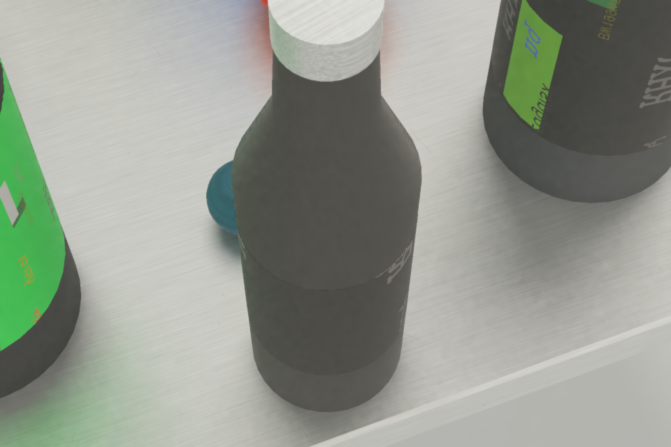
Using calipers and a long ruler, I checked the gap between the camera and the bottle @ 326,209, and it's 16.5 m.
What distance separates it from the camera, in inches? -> Roughly 16.5 inches. The 16.5 m figure must have the wrong number or unit.
